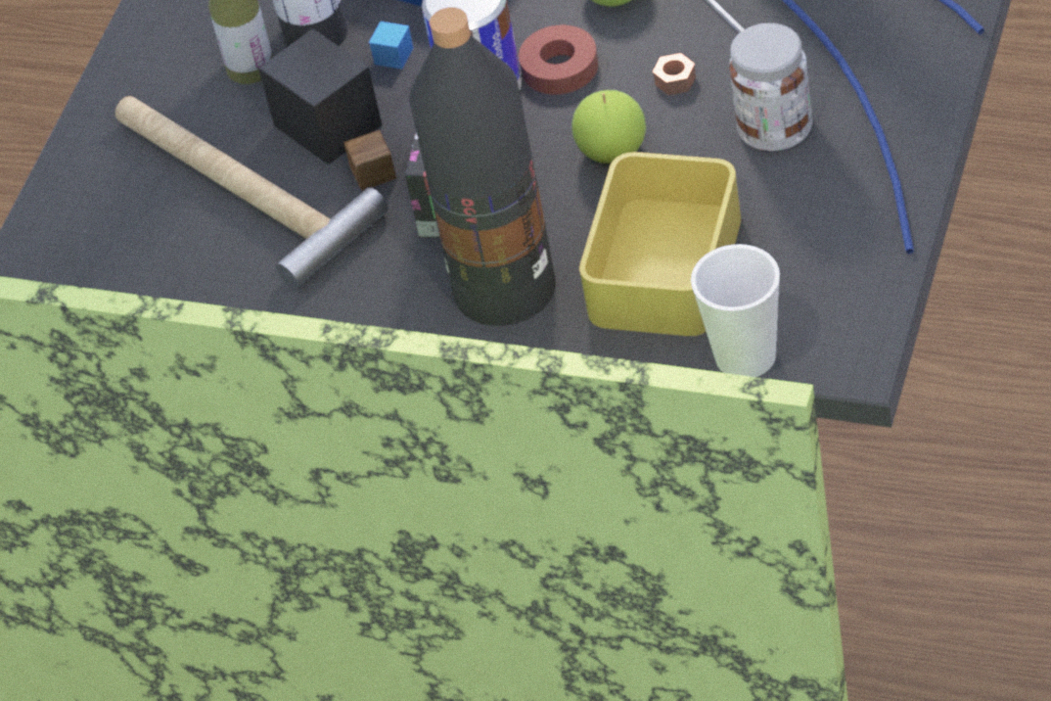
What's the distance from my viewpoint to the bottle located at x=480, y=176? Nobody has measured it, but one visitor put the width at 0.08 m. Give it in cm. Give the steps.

Real size ~ 8.7 cm
Edges: (426, 176), (532, 155)
Size in pixels = sqrt((532 - 426)**2 + (176 - 155)**2) = 108 px
Focal length ~ 3330 px
Distance = focal length * real size / size in pixels = 3330 * 8.7 / 108 = 268.2 cm
